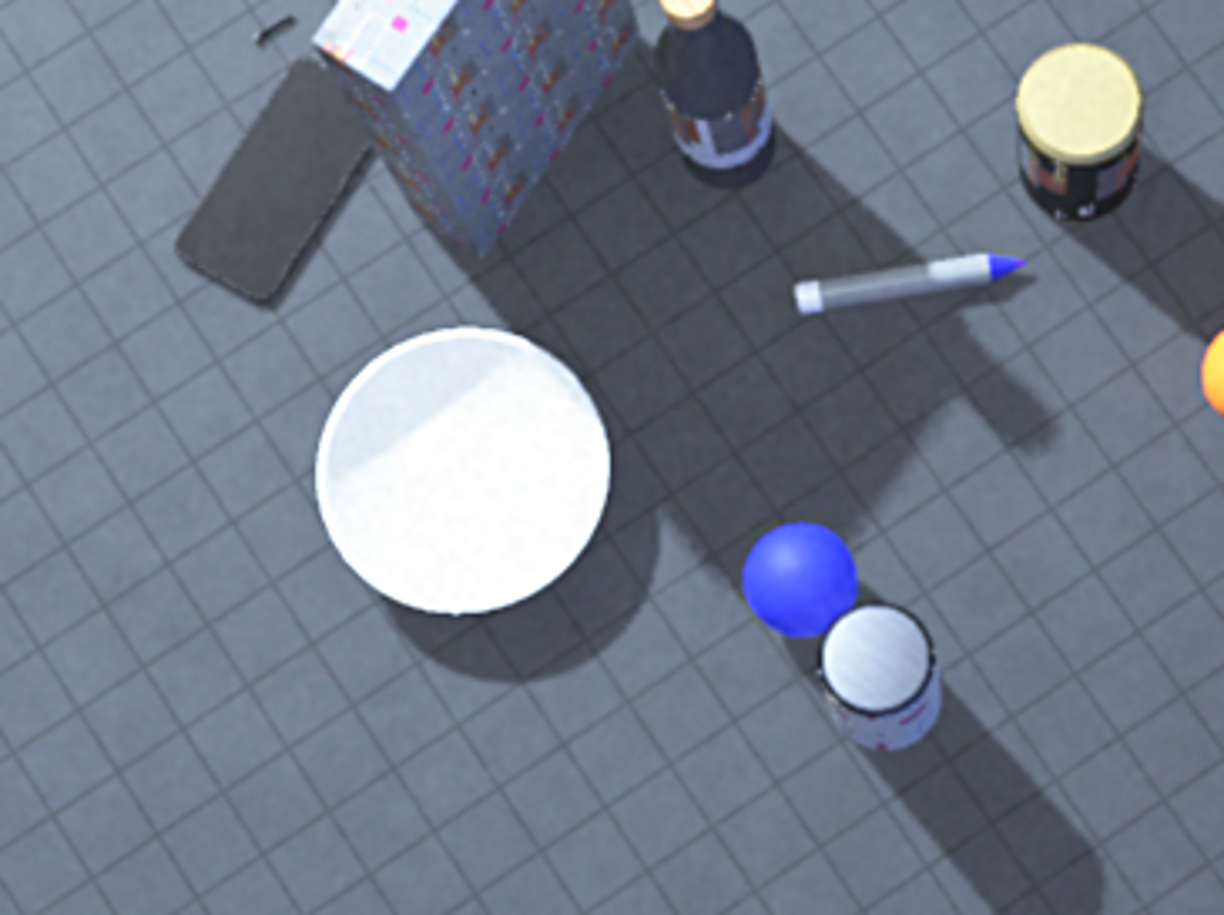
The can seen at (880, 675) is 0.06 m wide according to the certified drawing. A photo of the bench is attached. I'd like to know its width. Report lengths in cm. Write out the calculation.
Actual size ≈ 6.0 cm, as given
There's nothing to calculate: the width is 6.0 cm.
